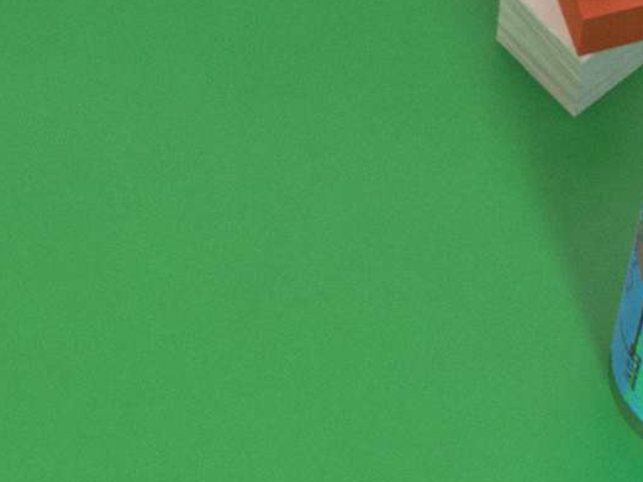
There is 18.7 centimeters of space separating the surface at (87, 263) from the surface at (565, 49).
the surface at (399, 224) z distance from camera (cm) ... 91.4
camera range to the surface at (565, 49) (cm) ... 89.8
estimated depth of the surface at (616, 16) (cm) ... 87.3
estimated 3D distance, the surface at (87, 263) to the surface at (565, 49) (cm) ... 18.7
